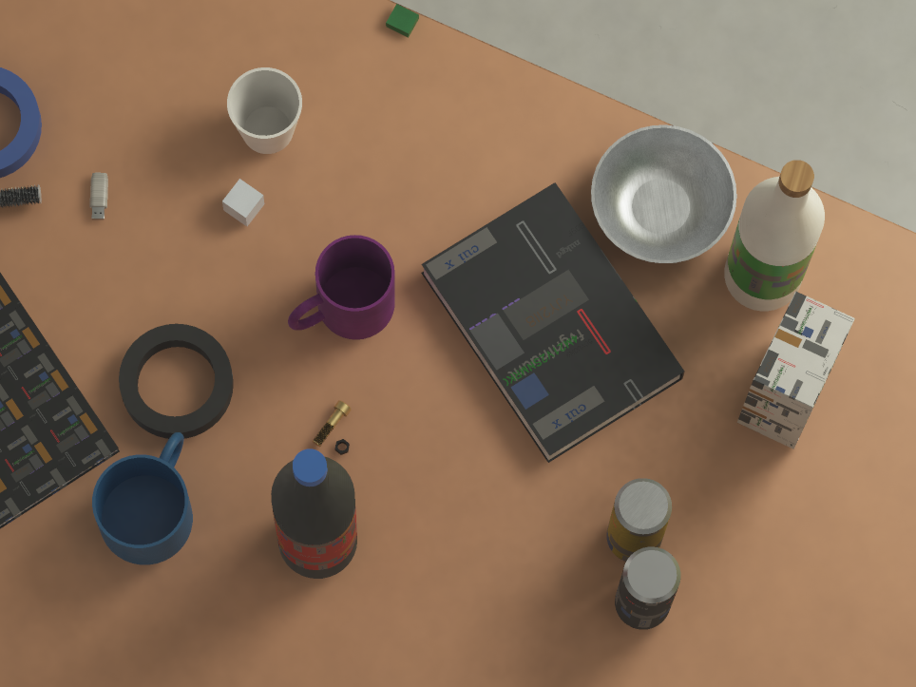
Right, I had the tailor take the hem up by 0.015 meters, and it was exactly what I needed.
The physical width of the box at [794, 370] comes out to 0.06 meters.
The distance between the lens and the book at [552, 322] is 3.32 meters.
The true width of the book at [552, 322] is 0.16 meters.
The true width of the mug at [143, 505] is 0.09 meters.
